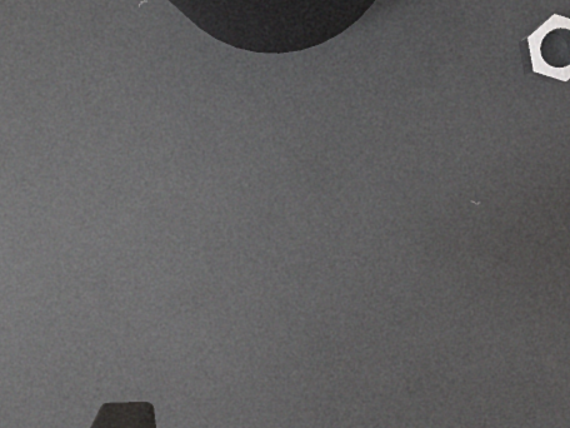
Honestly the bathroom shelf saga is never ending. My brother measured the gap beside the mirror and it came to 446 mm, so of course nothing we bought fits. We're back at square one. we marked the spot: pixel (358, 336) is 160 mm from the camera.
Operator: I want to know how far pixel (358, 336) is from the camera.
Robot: 160 mm
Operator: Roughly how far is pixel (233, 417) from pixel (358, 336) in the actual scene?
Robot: 40 mm
